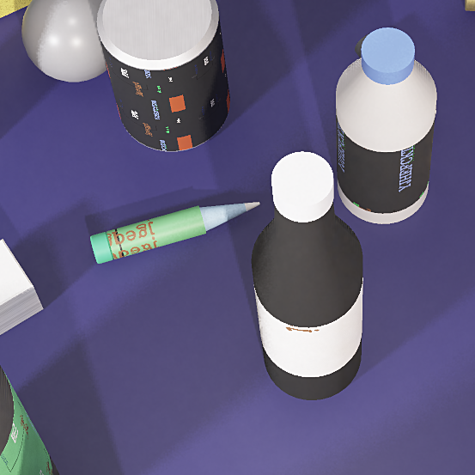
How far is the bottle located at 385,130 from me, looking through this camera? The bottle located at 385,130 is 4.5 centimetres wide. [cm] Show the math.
Real size ≈ 4.5 cm (given)
Endpoints: (336, 125), (434, 125)
Apparent size = 434 − 336 = 98 px
Focal length ≈ 1560 px
Depth = focal length × real size ÷ apparent size = 1560 × 4.5 ÷ 98 = 71.6 cm
